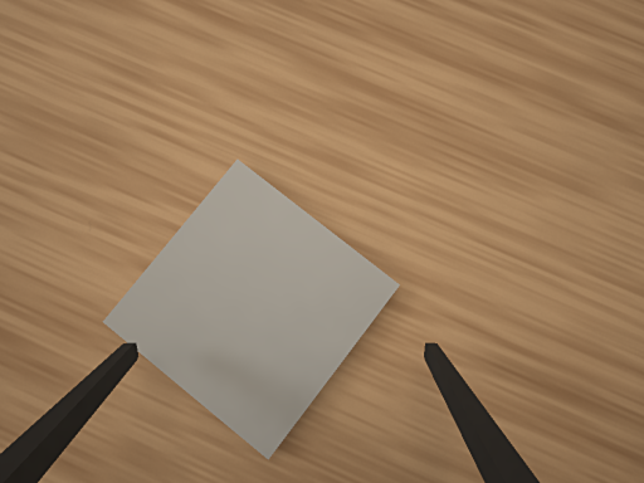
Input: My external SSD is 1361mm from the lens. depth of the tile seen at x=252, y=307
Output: 116mm.
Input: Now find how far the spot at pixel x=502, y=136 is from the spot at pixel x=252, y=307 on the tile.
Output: 117mm.
